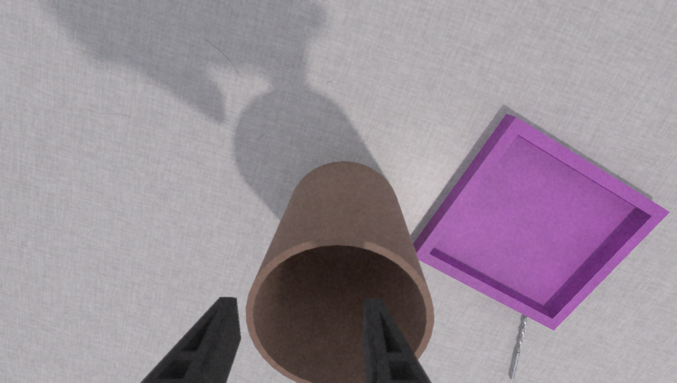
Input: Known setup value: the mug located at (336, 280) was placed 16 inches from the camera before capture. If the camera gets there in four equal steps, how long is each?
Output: It works out to 4 inches.
